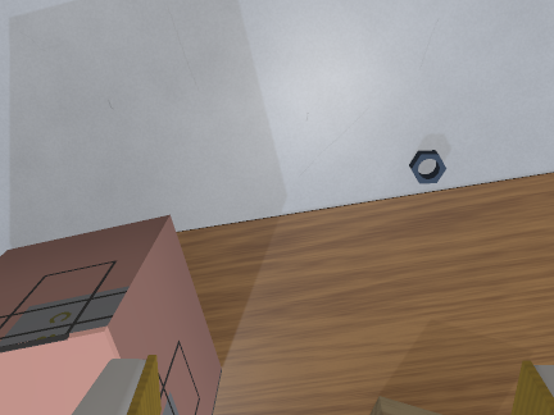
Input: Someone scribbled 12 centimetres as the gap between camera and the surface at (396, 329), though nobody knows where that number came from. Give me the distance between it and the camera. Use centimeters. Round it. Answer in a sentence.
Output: The surface at (396, 329) has a depth from the camera of 21 centimetres.
